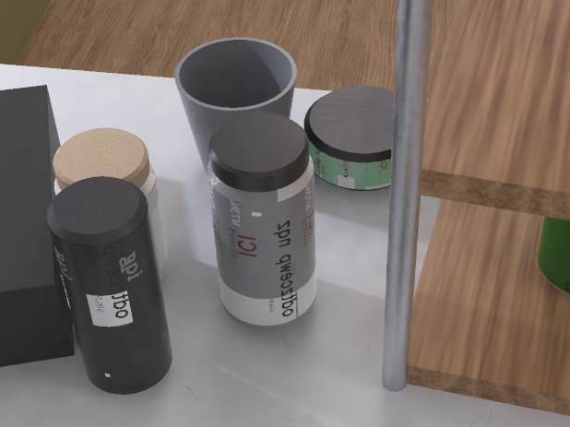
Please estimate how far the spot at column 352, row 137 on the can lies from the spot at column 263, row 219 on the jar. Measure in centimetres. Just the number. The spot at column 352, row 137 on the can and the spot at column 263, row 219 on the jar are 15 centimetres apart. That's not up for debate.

15

